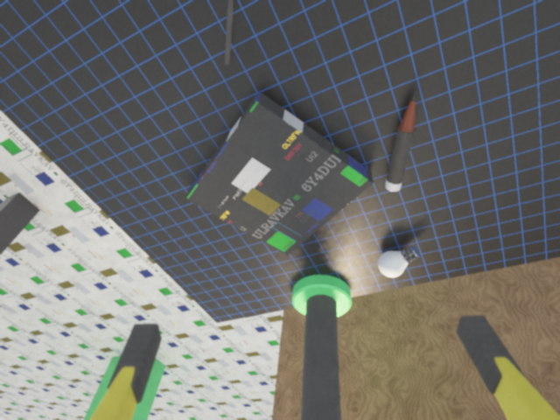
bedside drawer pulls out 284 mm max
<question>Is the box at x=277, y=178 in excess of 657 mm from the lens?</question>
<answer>no</answer>
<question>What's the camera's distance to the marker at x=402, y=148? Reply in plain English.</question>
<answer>373 mm from the camera.</answer>
